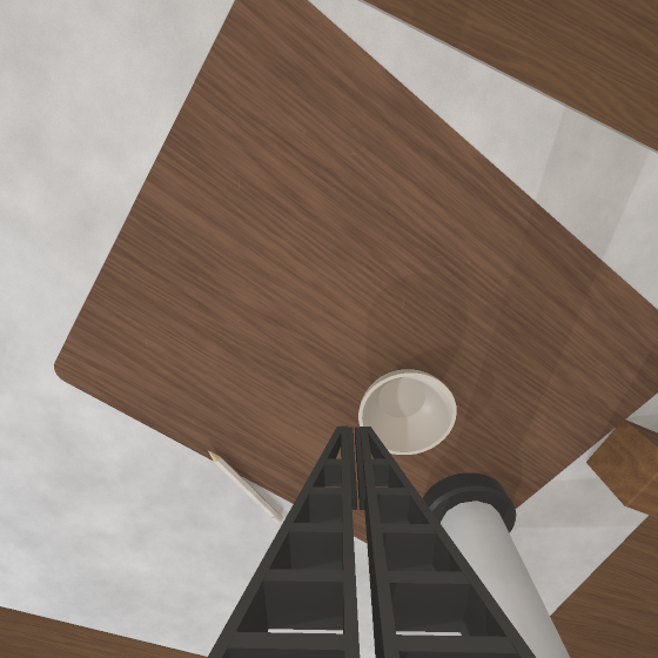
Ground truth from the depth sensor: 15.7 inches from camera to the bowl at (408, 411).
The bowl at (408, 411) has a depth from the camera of 15.7 inches.
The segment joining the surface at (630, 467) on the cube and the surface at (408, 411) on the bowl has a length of 8.8 inches.
